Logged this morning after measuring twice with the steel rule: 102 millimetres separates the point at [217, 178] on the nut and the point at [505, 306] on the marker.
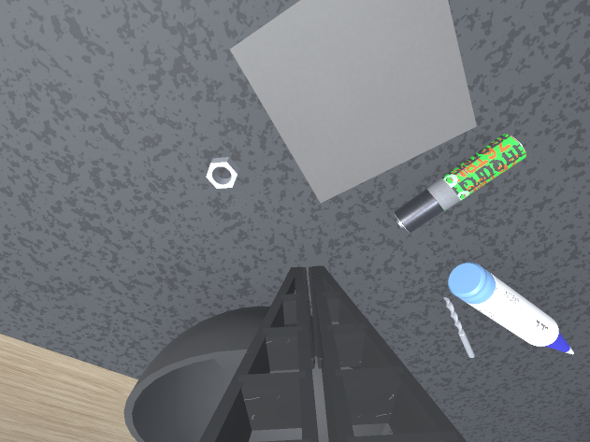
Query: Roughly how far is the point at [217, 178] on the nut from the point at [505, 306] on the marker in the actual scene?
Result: 102 millimetres
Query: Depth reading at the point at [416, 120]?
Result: 49 millimetres
